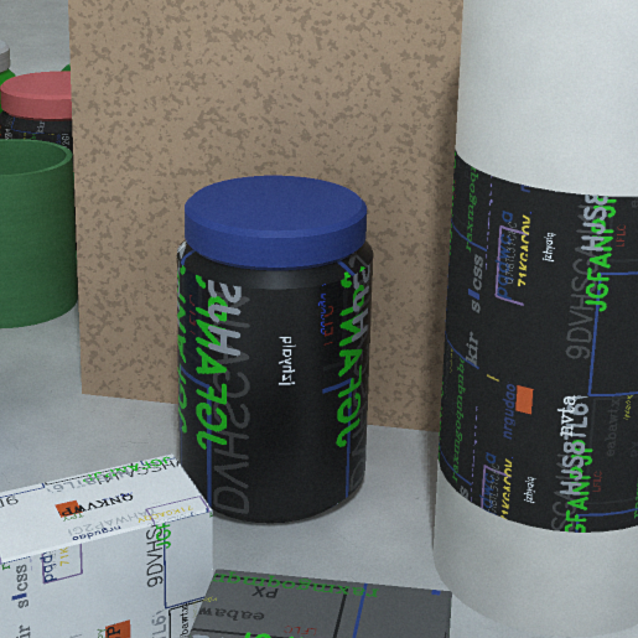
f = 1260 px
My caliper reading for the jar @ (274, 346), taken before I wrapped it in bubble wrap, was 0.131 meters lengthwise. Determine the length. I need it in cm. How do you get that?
True size ≈ 13.1 cm (your figure)
No estimate is needed, so the answer is 13.1 cm.
